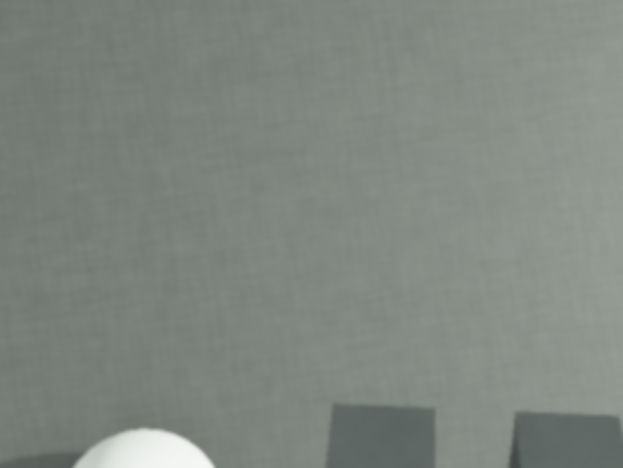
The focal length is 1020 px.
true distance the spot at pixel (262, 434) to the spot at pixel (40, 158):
13.9cm
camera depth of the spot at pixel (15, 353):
39.8cm
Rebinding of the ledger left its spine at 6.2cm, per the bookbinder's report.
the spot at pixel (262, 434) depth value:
40cm
